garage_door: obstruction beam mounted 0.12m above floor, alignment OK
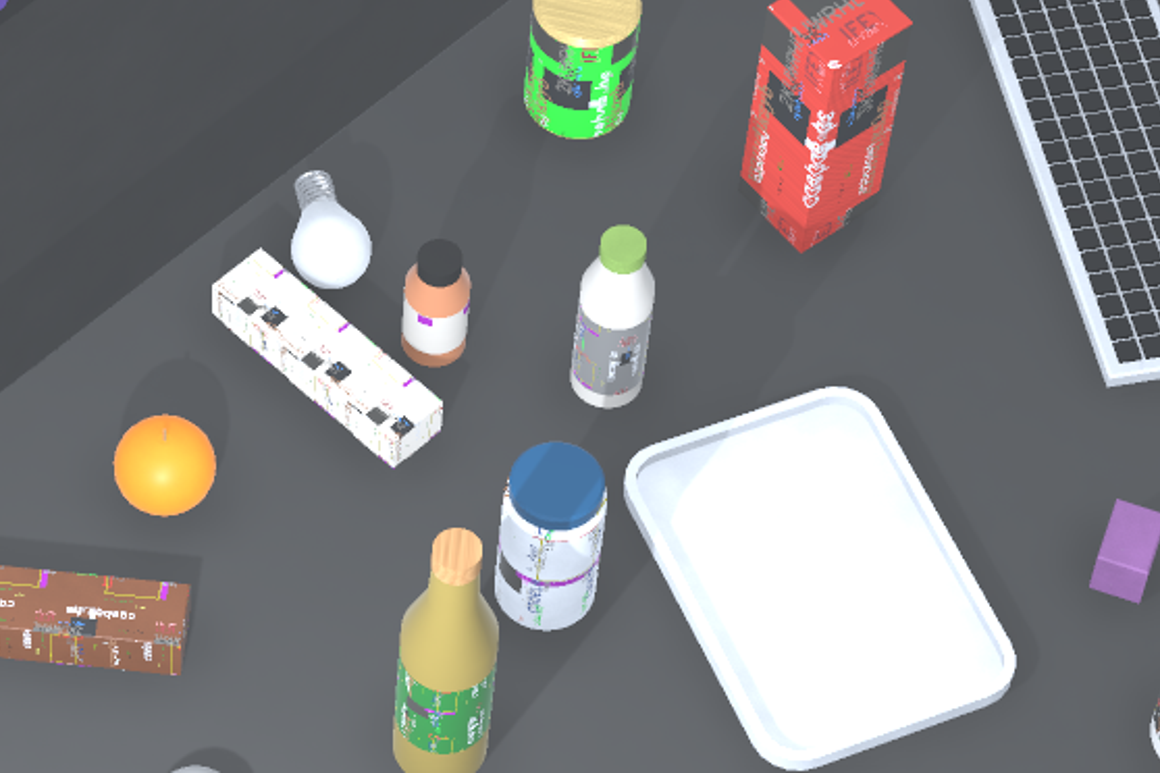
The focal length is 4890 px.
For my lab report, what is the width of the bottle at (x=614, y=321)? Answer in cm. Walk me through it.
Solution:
Depth ≈ 318.9 cm
Opposite edges: (579, 311), (649, 320)
Size in pixels = sqrt((649 - 579)^2 + (320 - 311)^2) = 71 px
Real size = depth * size in pixels / focal length = 318.9 * 71 / 4890 = 4.6 cm
